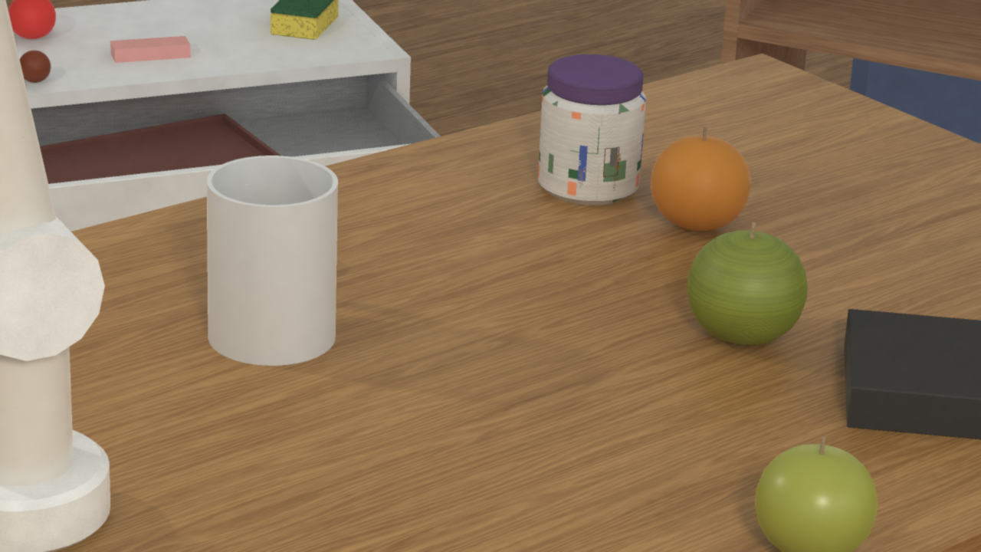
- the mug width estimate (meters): 0.08
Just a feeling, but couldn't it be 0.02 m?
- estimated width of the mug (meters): 0.08
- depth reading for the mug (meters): 1.52
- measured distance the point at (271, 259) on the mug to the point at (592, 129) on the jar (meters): 0.34
